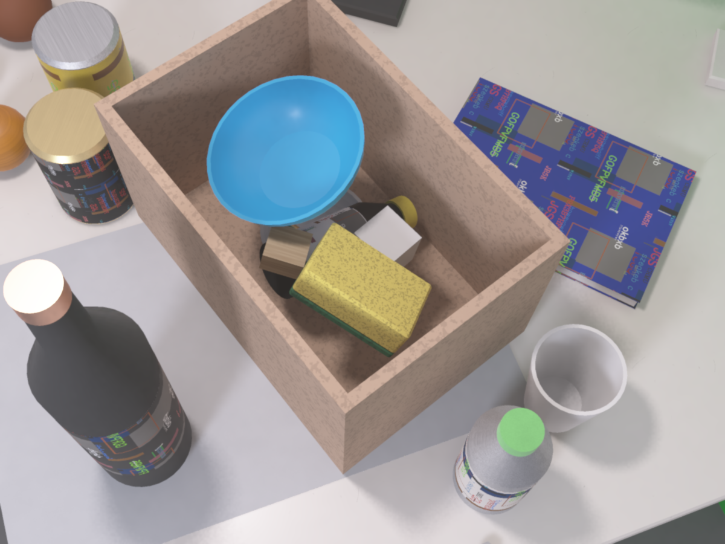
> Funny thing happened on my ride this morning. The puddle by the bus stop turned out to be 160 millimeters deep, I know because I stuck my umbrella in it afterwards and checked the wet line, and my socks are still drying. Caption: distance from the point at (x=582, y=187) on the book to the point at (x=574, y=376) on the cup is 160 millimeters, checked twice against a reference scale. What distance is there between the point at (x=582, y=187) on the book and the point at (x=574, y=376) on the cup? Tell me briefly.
160 millimeters, as you mentioned.
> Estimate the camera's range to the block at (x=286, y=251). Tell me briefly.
579 millimeters from the camera.
